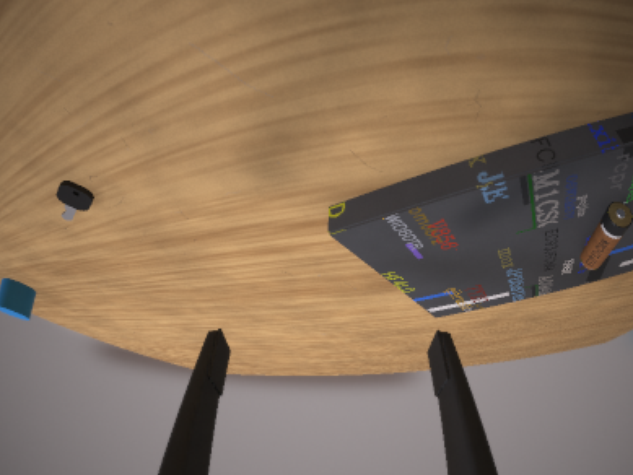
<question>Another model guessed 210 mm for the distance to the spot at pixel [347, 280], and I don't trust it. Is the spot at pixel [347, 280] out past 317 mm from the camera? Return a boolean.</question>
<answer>false</answer>
